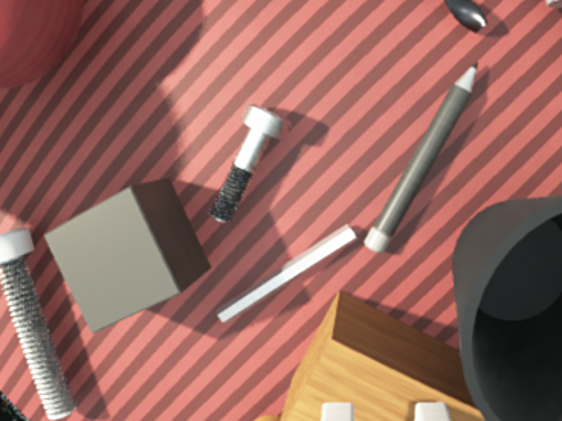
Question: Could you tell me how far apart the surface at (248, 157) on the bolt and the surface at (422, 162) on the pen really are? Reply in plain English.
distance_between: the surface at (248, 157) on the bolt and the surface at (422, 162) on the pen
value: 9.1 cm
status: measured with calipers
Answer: Straight line: 9.1 cm.

